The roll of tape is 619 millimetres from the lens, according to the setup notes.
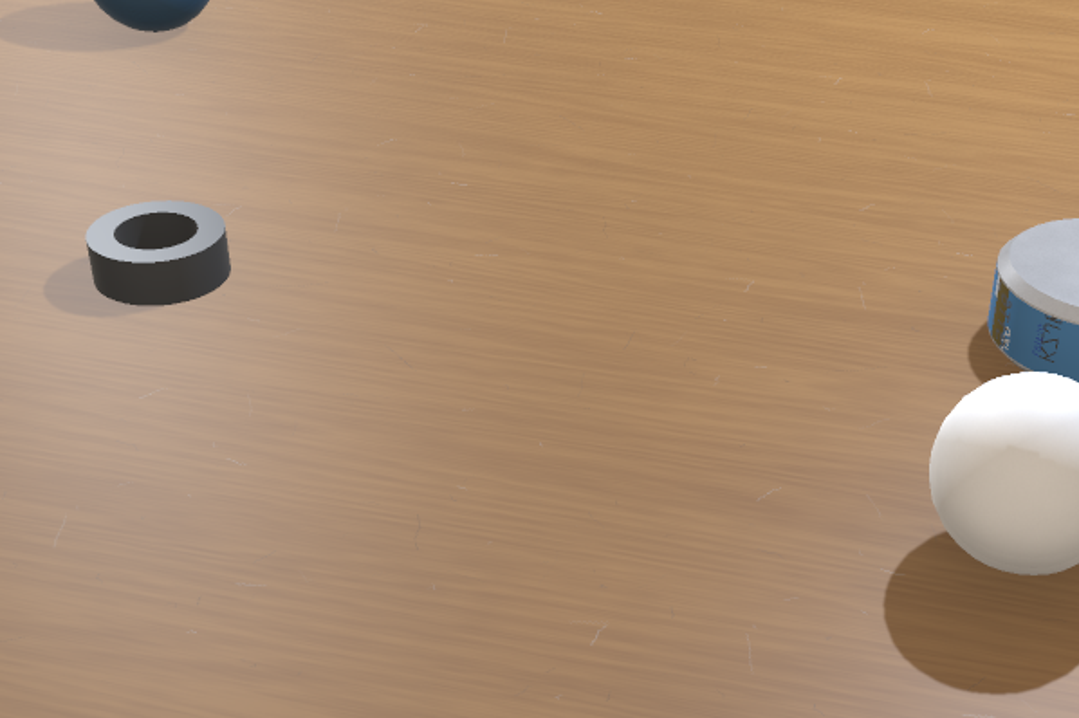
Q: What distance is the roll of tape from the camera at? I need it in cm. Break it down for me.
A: Depth = 61.9 cm (from the question)
No estimate is needed, so the answer is 61.9 cm.
